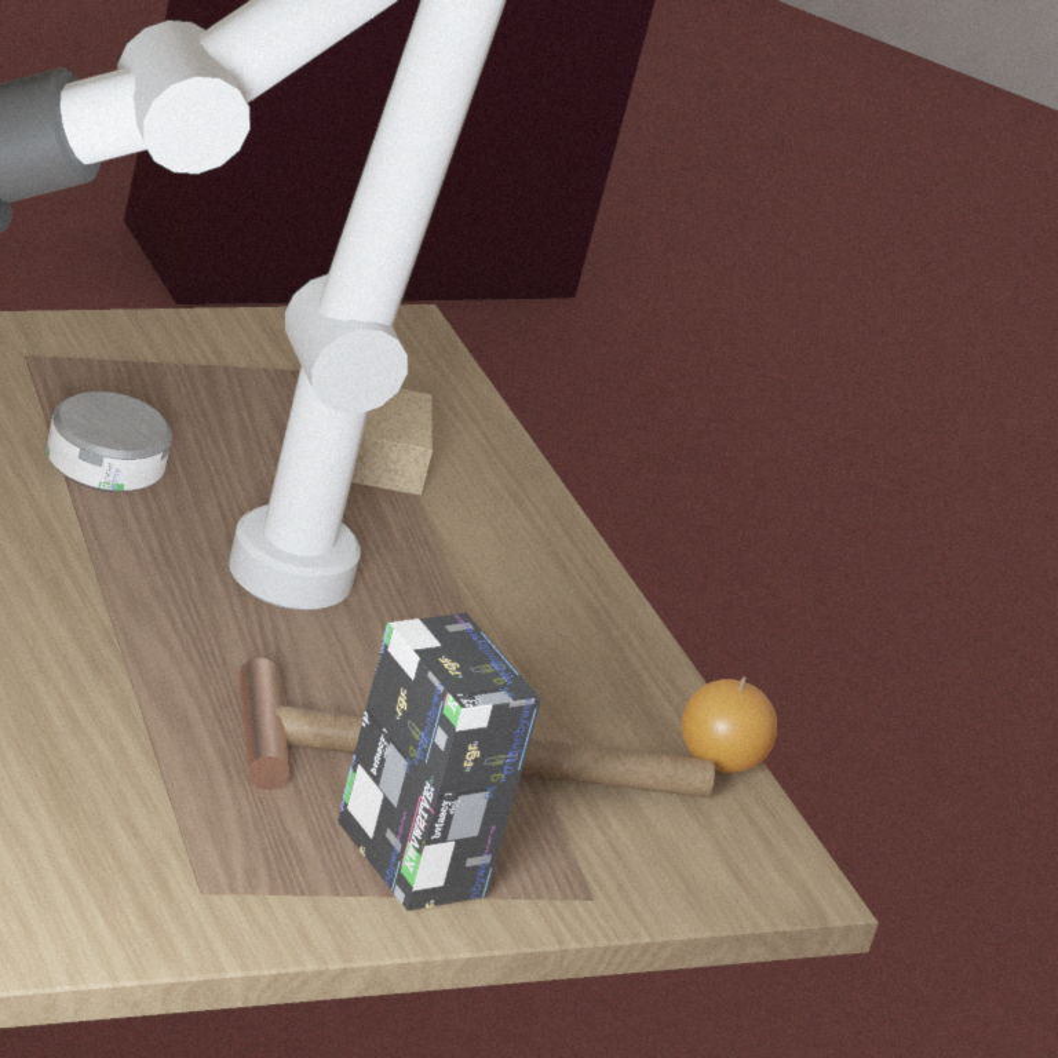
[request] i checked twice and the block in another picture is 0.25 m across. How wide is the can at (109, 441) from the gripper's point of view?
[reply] 0.08 m
